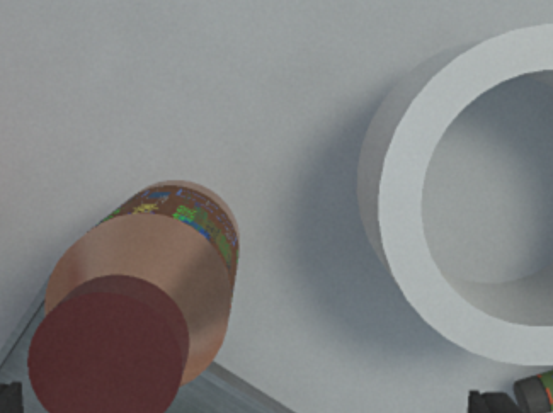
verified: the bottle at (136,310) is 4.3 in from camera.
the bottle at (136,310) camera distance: 4.3 in
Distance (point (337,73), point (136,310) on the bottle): 4.2 in
